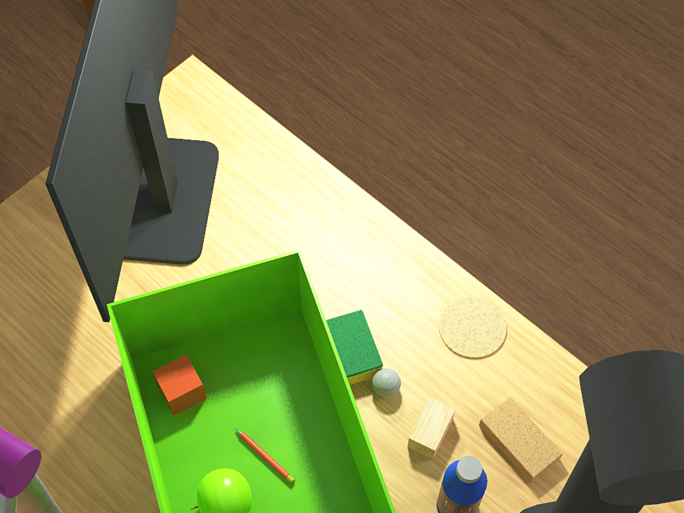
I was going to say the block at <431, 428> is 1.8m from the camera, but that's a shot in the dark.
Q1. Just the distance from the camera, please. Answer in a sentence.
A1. The depth is 1.47m.

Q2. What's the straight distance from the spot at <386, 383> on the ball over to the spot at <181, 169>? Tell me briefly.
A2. Estimated: 0.48m.

